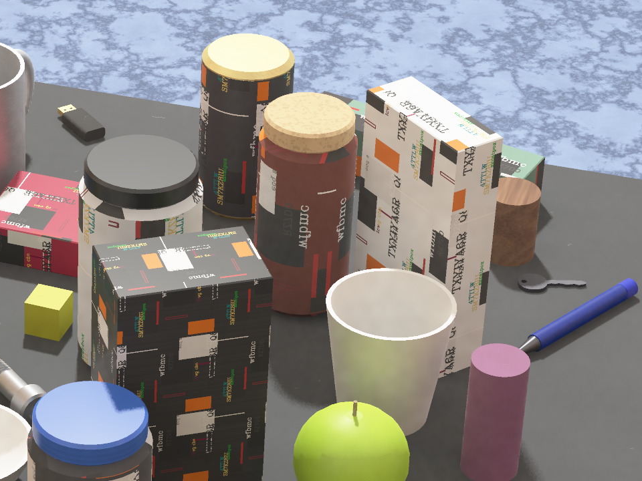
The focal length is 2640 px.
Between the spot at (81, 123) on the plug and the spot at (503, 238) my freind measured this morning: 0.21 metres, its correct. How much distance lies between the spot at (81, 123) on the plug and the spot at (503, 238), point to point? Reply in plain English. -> I get 0.21 metres.
